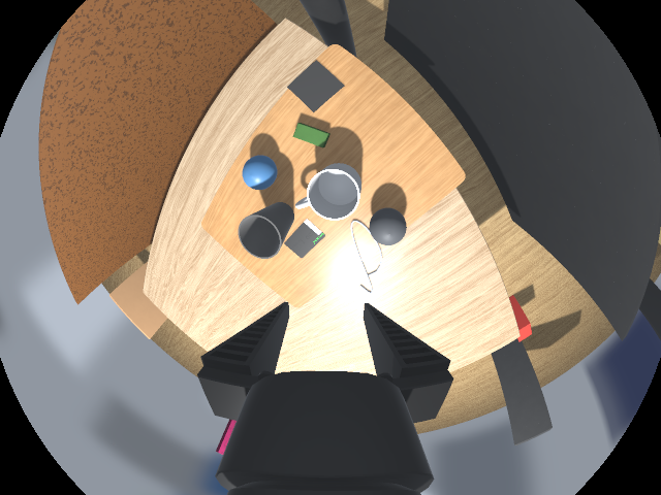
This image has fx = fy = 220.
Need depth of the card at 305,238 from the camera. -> 18.3 in
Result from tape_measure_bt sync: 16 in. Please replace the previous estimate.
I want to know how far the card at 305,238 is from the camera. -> 16 in
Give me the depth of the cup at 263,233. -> 14.5 in
